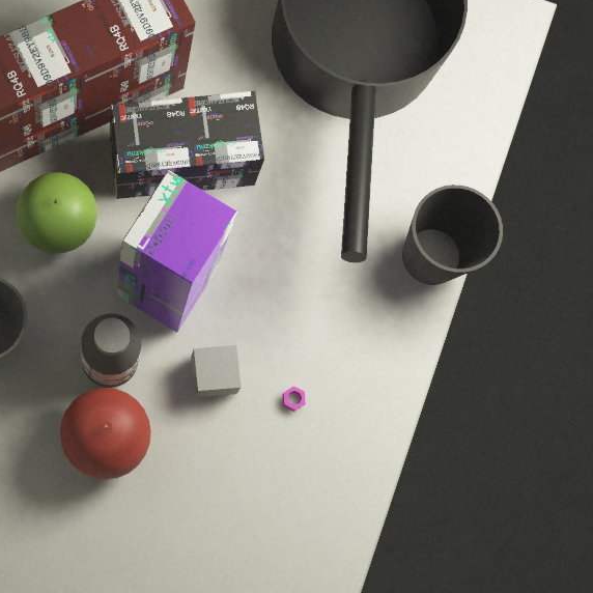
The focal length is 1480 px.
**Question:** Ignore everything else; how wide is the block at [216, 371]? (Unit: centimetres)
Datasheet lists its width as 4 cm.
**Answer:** 4

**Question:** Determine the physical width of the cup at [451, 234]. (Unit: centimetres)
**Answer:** 9

